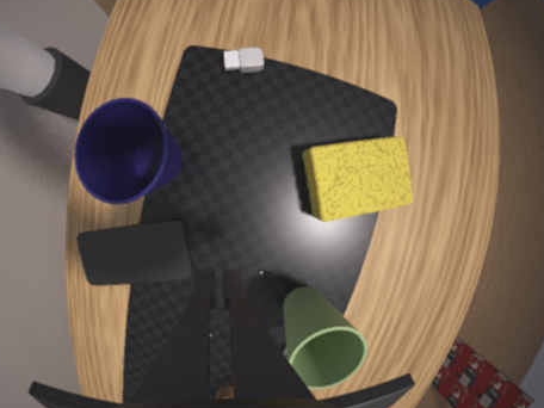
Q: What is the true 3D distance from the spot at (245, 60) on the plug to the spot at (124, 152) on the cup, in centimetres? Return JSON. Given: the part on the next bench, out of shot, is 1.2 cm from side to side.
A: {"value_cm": 16.4}
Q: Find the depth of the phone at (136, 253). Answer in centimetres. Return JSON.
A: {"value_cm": 25.8}
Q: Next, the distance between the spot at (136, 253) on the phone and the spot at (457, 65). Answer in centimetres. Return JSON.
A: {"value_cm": 54.3}
